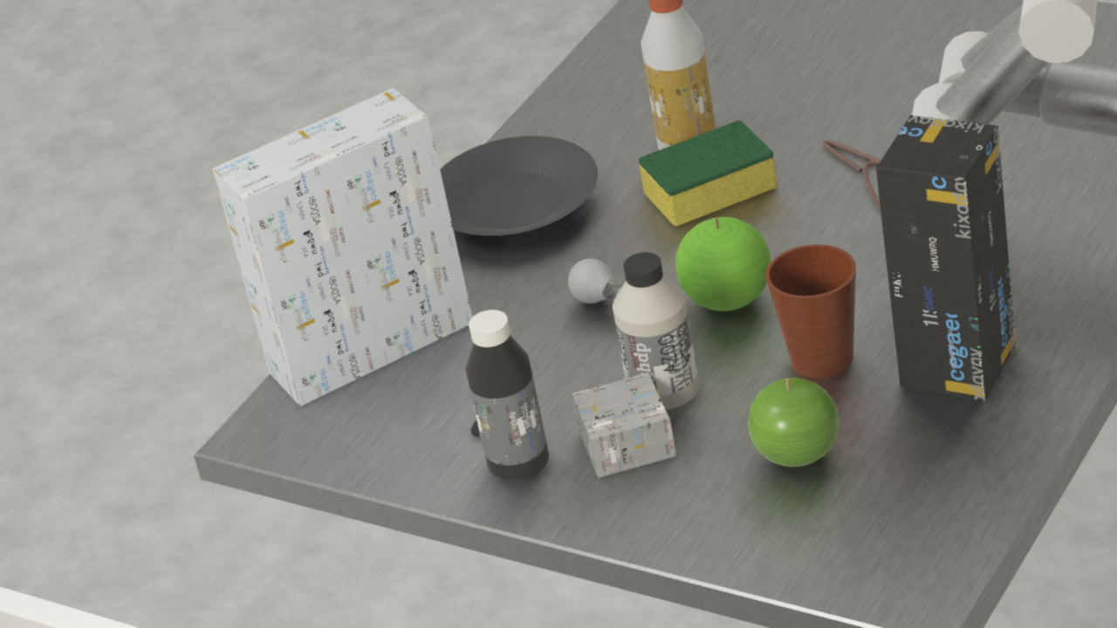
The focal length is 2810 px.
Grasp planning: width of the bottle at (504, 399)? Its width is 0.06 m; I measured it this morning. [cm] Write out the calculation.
True size ≈ 6.0 cm (as stated)
No estimate is needed, so the answer is 6.0 cm.
